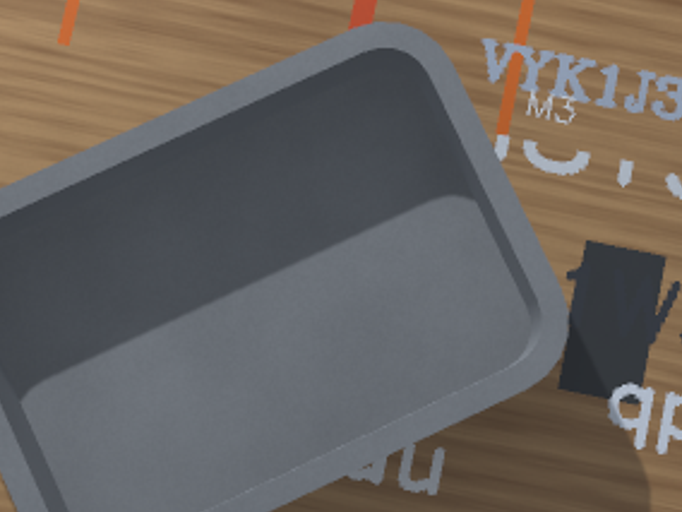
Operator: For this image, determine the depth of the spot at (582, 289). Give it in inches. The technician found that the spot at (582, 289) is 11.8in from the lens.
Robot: 11.8
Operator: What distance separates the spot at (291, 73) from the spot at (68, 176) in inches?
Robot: 2
